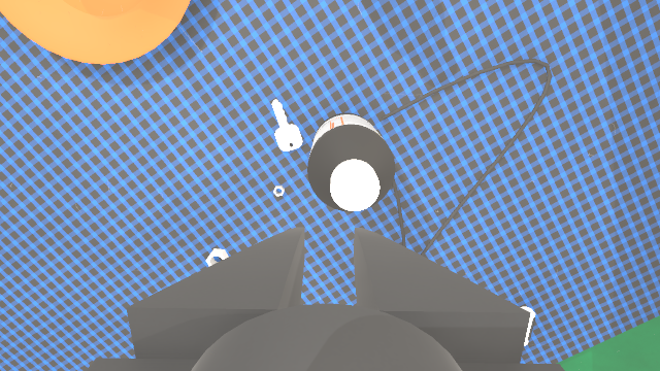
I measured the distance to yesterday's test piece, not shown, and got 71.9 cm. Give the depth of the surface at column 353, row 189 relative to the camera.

Somewhere near 21.5 cm.

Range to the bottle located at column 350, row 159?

Looks like 22.6 cm.

